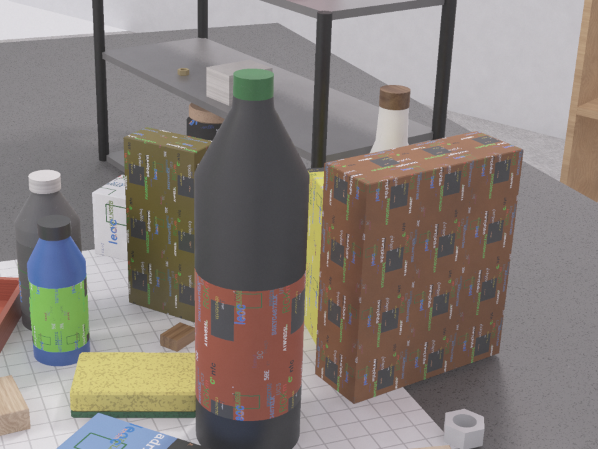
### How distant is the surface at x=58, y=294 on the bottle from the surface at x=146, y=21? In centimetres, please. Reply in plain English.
I'd say 458.8 centimetres.

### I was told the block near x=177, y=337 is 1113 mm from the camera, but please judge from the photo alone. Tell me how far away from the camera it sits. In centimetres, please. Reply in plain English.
Roughly 103.8 centimetres from the viewpoint.

